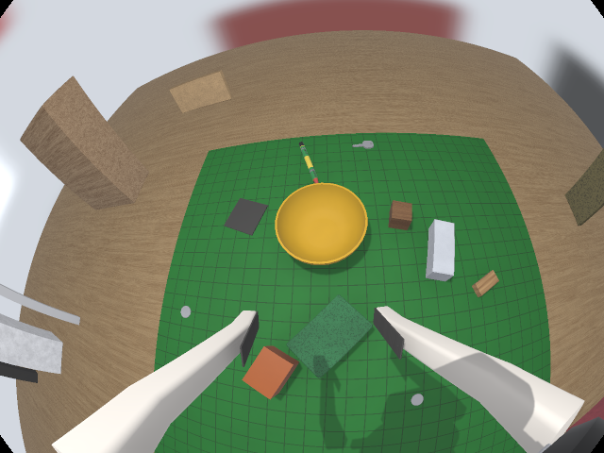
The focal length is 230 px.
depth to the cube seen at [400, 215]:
330 millimeters
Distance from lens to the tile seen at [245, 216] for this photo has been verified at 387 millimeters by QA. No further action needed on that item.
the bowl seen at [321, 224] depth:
354 millimeters
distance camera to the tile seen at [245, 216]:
387 millimeters
